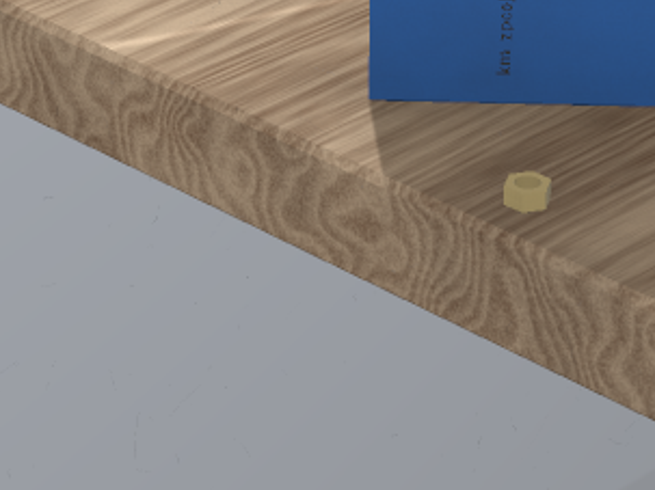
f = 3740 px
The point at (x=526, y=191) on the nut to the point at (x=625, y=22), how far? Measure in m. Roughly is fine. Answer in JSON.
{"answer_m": 0.06}

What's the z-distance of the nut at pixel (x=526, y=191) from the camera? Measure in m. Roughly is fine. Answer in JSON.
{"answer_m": 0.83}

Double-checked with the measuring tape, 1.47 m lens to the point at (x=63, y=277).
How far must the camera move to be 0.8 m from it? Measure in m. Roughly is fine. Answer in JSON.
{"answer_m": 0.67}

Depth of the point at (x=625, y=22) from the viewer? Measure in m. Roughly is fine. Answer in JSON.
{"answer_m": 0.87}

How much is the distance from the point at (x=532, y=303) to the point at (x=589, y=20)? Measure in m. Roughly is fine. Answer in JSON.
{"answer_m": 0.08}

